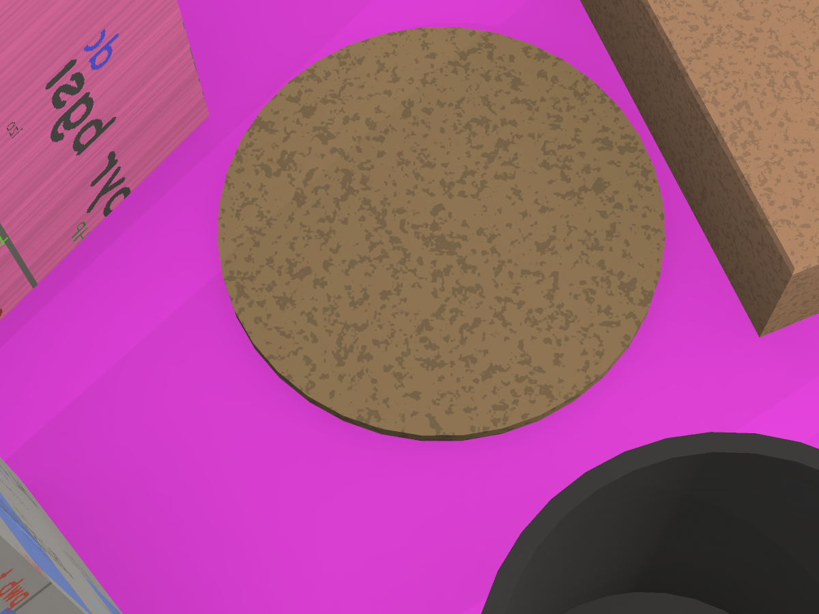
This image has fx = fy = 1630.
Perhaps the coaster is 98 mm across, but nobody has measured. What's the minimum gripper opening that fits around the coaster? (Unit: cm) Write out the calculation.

Distance from the camera ≈ 35.5 cm
Edges: (218, 234), (665, 234)
Size in pixels = 665 - 218 = 447 px
Physical size = distance from the camera · size in pixels / focal length = 35.5 · 447 / 1630 = 9.7 cm
